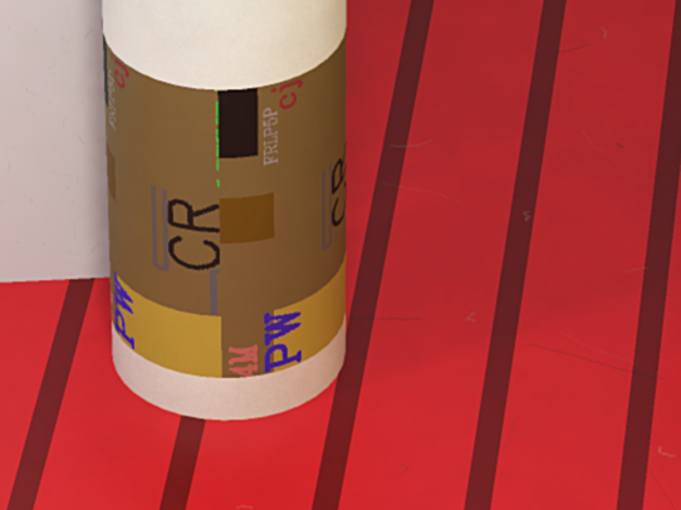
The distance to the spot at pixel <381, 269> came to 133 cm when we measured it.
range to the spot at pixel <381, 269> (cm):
133
